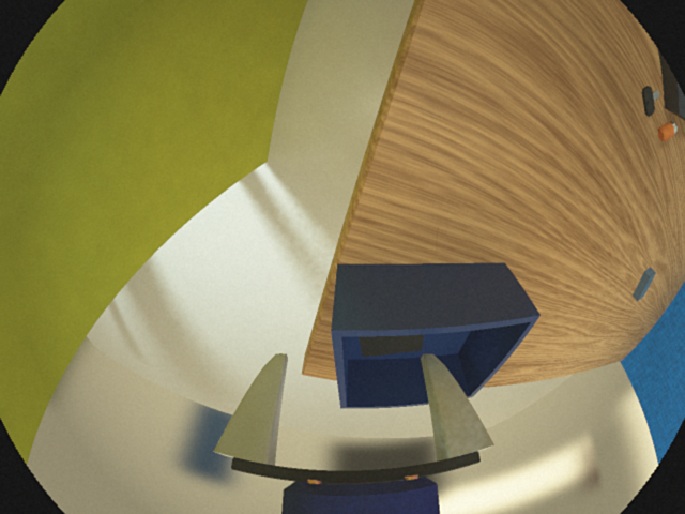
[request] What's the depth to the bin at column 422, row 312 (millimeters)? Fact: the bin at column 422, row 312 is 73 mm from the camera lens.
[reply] 73 mm.
